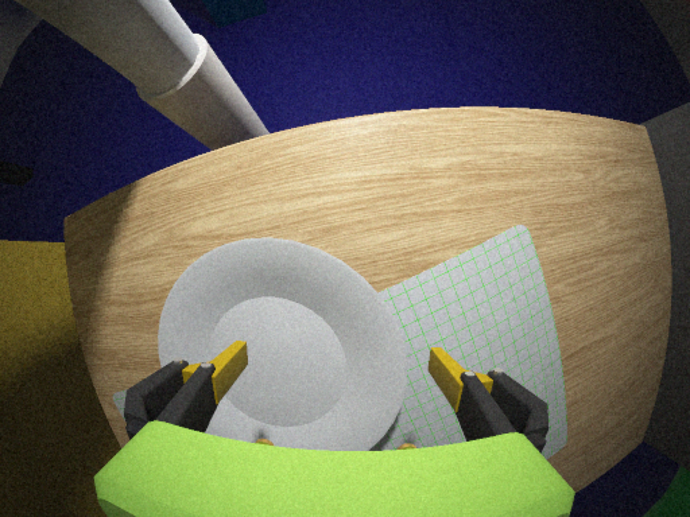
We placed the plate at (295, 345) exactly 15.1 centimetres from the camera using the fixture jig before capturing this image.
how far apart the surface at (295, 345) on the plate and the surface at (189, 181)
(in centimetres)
12.5
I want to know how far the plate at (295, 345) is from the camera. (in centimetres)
15.1
